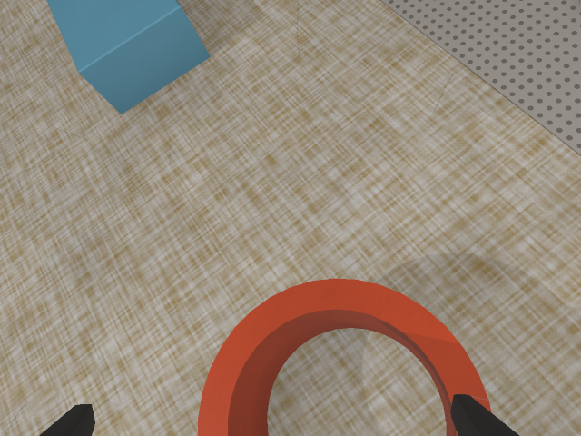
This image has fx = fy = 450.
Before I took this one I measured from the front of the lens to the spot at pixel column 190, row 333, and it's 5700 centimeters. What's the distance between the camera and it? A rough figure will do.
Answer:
Roughly 23 centimeters. The 5700 centimeters figure must have the wrong number or unit.
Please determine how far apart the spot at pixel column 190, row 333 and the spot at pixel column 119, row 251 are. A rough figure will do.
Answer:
approximately 7 centimeters
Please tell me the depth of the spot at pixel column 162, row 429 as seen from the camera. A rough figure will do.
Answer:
approximately 21 centimeters
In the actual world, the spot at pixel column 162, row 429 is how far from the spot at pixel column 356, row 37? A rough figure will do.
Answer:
approximately 23 centimeters
